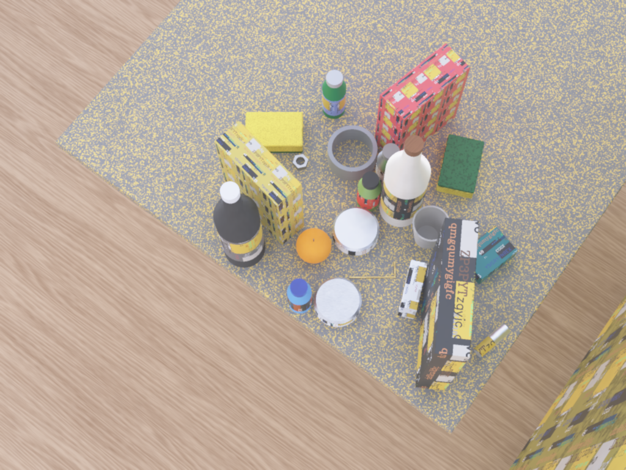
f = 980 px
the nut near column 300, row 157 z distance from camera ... 1.84 meters
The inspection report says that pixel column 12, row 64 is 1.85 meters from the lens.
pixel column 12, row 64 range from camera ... 1.85 meters
